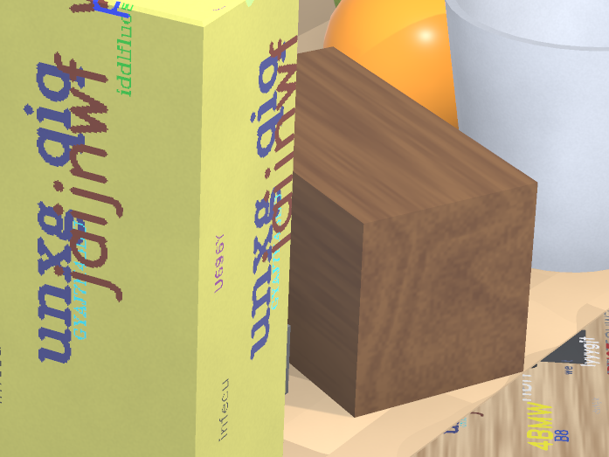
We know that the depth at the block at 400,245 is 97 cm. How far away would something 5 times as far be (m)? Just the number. 4.85
